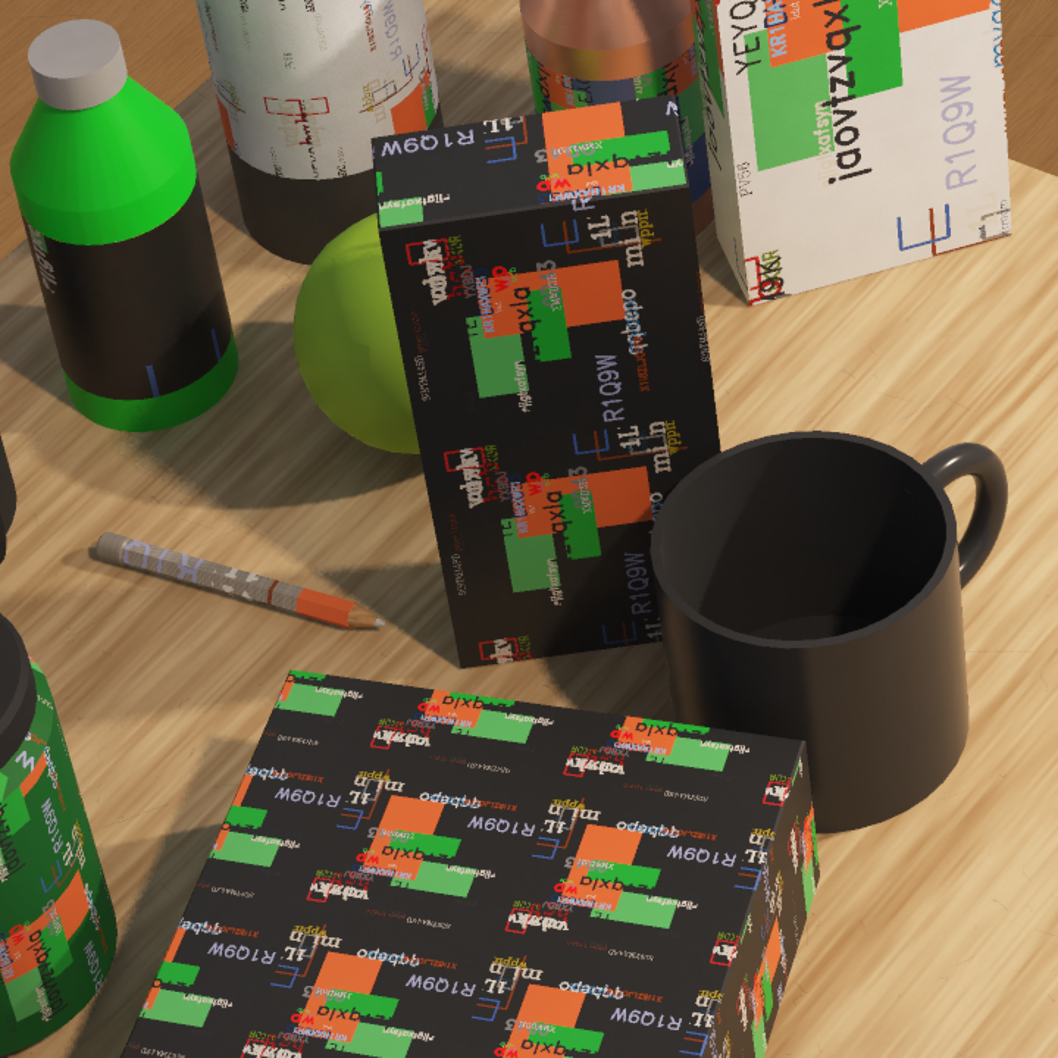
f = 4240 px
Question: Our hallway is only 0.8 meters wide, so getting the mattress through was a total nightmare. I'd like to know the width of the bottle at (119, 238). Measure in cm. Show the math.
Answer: Distance from the camera ≈ 139.1 cm
Edges: (30, 246), (203, 203)
Apparent size = √((203 − 30)² + (246 − 203)²) = 178 px
Real size = distance from the camera × apparent size ÷ focal length = 139.1 × 178 ÷ 4240 = 5.8 cm
